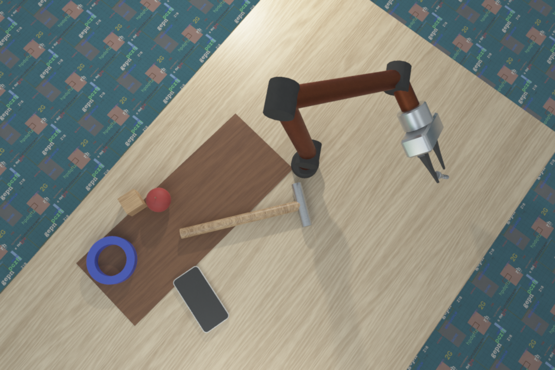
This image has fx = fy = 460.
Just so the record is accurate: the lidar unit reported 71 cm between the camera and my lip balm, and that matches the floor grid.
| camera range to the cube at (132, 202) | 111 cm |
